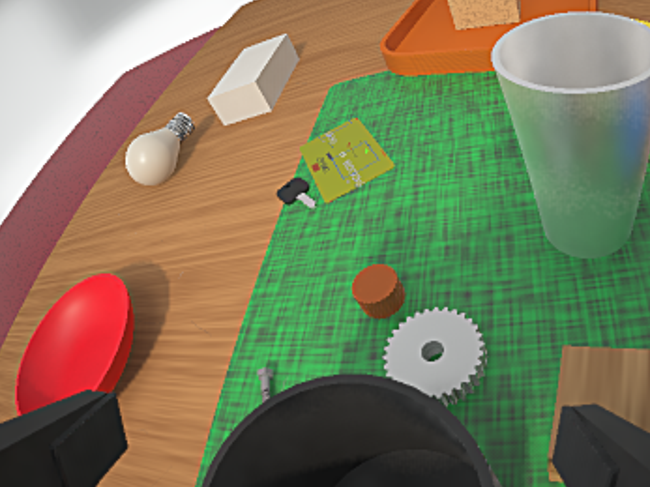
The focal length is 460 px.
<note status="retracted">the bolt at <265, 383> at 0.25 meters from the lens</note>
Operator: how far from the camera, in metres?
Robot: 0.229 meters
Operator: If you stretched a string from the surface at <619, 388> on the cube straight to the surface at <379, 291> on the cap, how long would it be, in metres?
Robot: 0.125 meters
